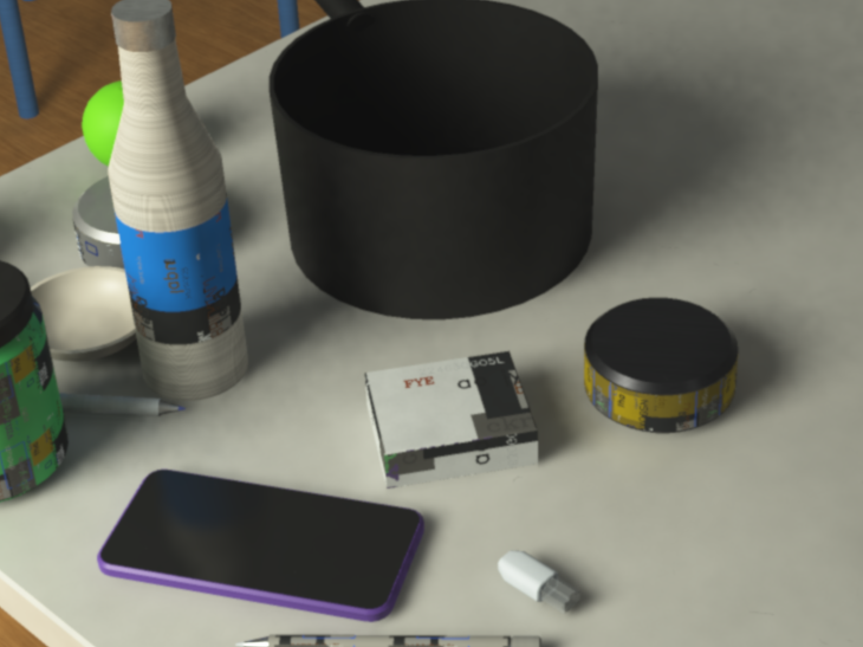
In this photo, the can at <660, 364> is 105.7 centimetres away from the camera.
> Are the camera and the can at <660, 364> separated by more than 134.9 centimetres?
No.
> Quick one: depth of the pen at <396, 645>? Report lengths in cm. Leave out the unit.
91.2
